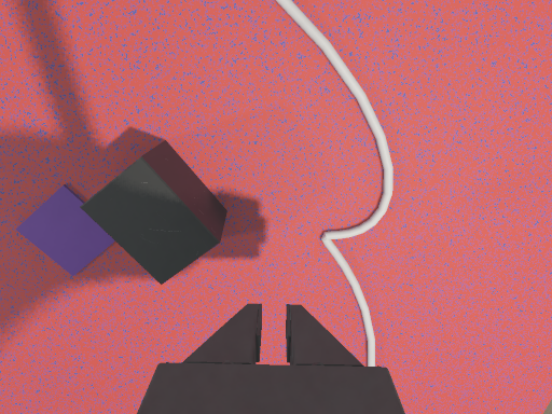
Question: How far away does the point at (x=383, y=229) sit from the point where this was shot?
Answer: ~270 millimetres

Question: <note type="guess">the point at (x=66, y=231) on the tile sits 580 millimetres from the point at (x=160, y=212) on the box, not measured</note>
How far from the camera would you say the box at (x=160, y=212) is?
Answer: ~198 millimetres

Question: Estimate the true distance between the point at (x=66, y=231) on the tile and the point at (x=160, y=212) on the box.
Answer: ~105 millimetres

